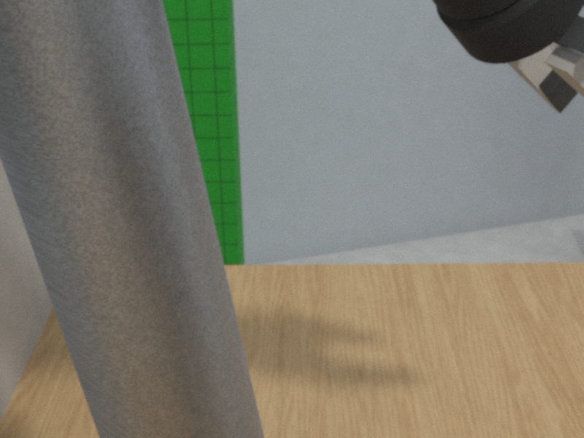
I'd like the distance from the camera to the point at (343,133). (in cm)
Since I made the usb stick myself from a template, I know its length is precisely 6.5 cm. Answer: Approx. 294.7 cm
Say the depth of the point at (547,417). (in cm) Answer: Approx. 91.8 cm
